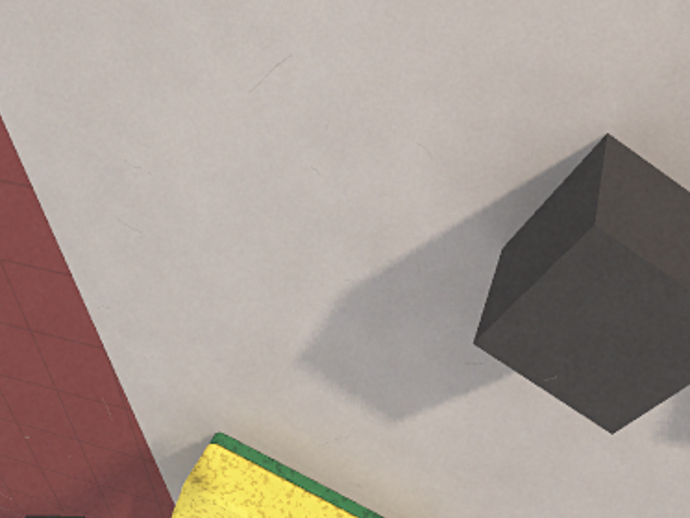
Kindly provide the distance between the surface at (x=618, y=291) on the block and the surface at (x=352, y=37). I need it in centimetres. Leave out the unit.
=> 9.2
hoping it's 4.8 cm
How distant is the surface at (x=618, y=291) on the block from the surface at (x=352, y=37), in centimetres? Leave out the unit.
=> 9.2
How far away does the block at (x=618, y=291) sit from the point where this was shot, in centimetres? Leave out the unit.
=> 14.4
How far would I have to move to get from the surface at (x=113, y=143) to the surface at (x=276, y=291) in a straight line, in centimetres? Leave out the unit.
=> 7.1
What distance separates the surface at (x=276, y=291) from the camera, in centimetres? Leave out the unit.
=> 24
